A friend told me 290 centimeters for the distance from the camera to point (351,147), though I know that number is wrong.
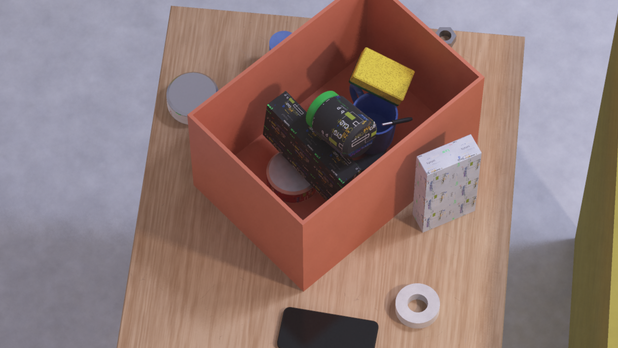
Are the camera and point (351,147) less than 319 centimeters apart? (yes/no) no
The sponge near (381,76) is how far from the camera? The depth is 391 centimeters.
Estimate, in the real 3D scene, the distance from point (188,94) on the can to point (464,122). approx 46 centimeters
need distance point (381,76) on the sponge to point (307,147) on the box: The distance is about 17 centimeters.
